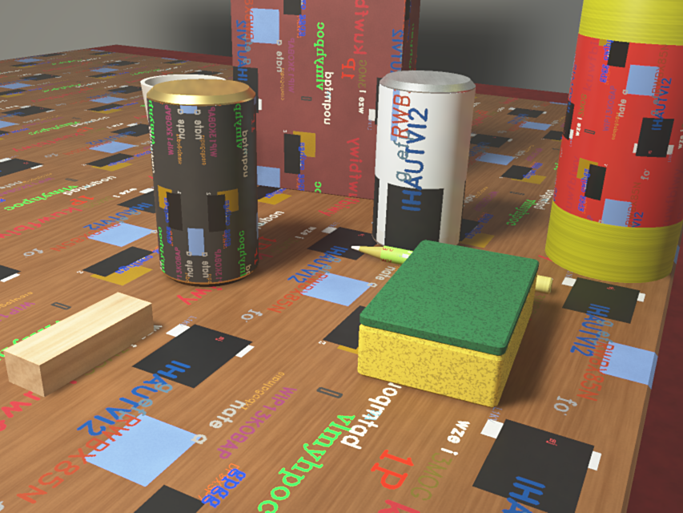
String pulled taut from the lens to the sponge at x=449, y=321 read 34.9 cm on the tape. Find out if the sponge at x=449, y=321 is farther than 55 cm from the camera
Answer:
Nope
